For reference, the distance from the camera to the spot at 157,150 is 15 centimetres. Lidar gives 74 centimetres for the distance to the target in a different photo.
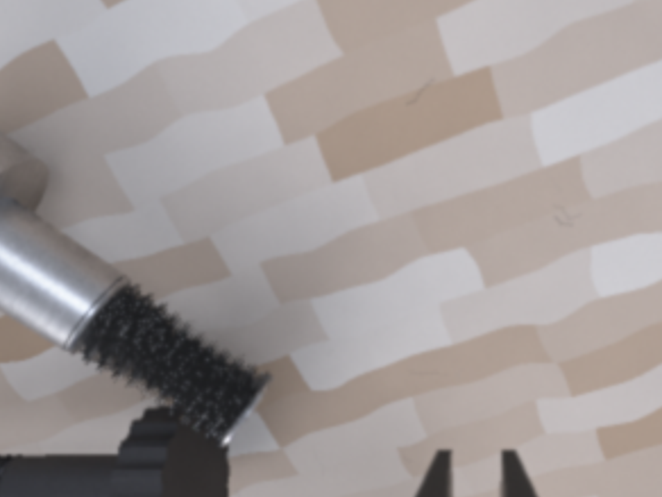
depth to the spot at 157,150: 15 centimetres
